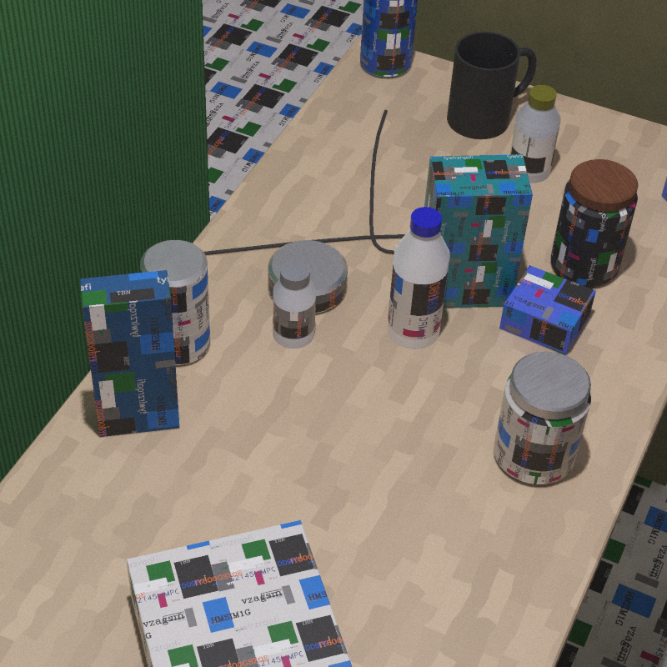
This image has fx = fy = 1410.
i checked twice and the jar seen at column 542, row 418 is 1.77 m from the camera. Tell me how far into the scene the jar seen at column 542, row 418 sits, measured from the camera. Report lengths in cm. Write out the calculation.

Distance = 177.0 cm (as stated)
Answer: 177.0 cm
